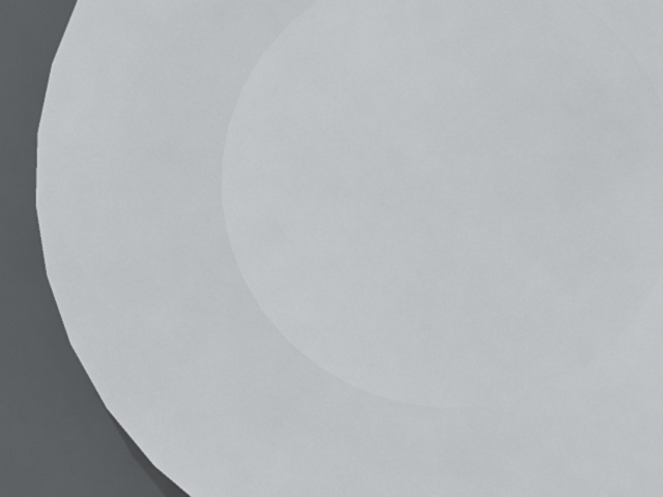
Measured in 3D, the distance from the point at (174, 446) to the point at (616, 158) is 13.1 cm.
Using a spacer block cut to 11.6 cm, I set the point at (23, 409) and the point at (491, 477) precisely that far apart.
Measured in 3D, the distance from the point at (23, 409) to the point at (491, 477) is 11.6 cm.
